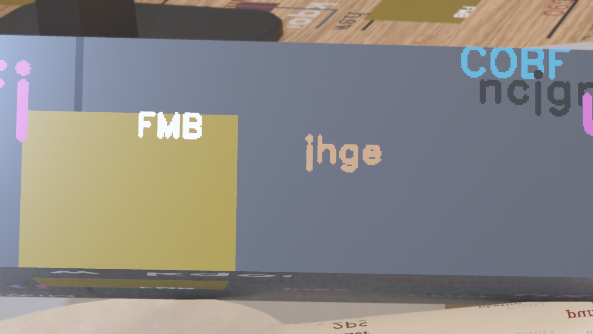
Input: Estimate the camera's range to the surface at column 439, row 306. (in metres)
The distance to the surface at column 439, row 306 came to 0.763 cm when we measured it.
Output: I think there's been a mix-up: it looks like 0.763 m, not 0.763 cm.
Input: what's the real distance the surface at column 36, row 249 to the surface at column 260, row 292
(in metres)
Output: ~0.121 m
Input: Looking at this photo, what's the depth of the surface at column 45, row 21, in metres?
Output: I'd say 1.003 m.
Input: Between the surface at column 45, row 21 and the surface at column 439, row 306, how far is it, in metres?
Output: Somewhere around 0.327 m.
